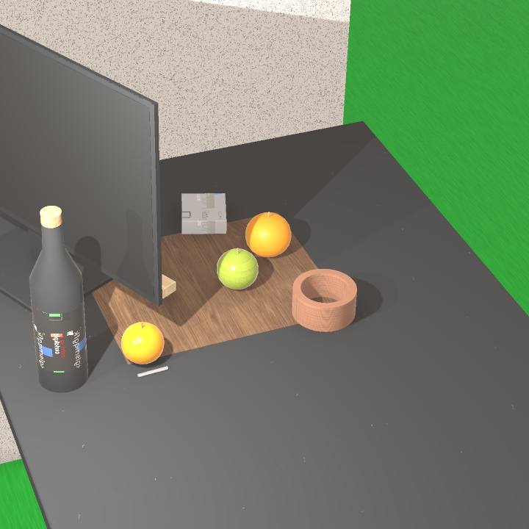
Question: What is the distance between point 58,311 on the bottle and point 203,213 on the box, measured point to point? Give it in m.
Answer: Somewhere around 0.49 m.

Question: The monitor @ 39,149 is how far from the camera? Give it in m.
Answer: Looks like 2.29 m.

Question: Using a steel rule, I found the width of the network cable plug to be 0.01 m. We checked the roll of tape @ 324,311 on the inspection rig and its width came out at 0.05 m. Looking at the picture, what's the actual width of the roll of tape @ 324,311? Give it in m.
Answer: The stated value is 0.05 m.

